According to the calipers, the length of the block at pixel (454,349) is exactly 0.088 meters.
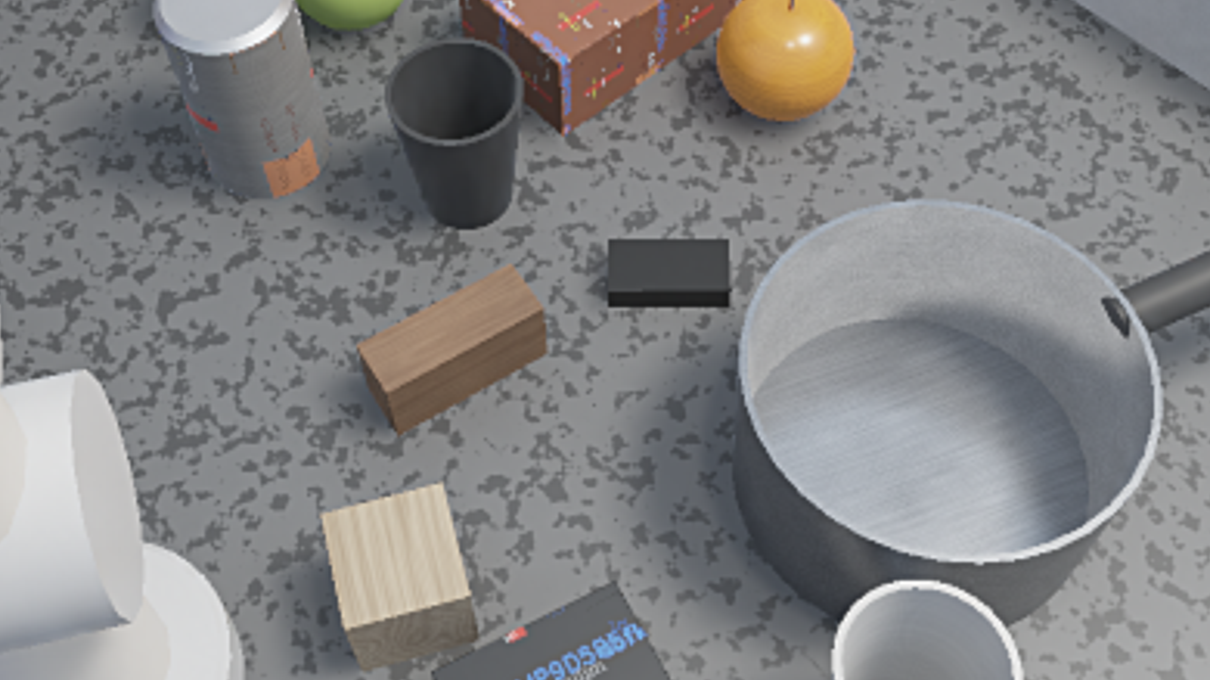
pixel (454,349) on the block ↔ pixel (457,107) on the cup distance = 0.145 meters
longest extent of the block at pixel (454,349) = 0.088 meters
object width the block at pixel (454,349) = 0.046 meters
